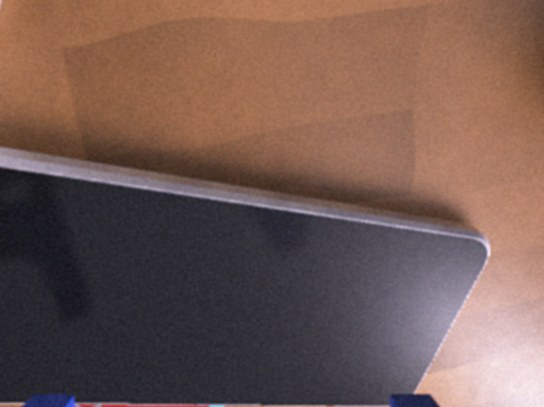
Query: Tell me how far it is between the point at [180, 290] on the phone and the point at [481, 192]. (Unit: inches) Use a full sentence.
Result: Taking depth into account, the point at [180, 290] on the phone and the point at [481, 192] are 3.8 inches apart.
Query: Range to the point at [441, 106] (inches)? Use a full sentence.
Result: The z-distance from the camera to the point at [441, 106] is 5.6 inches.
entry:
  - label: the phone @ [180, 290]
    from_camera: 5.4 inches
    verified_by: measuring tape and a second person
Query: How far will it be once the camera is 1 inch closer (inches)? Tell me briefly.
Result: It works out to 4.4 inches.
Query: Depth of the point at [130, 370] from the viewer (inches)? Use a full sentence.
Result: Seen from the camera, the point at [130, 370] lies at a depth of 5.7 inches.
